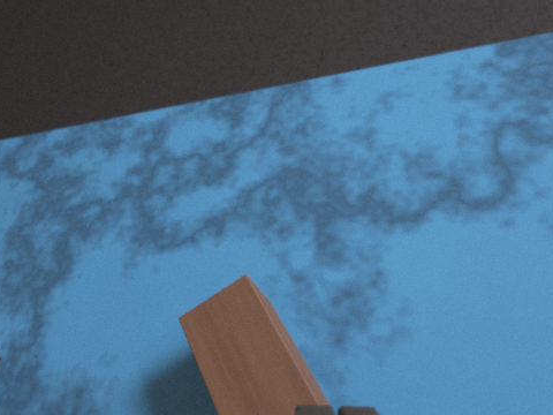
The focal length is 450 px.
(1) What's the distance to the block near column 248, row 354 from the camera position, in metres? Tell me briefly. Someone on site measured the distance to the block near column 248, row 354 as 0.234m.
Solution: The block near column 248, row 354 sits 0.234m from the camera.
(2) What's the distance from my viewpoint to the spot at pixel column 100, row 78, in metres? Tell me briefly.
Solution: Along the camera's viewing axis, the spot at pixel column 100, row 78 is 1.729m out.
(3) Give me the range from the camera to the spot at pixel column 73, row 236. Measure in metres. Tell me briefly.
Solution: The range from the camera to the spot at pixel column 73, row 236 is 0.383m.
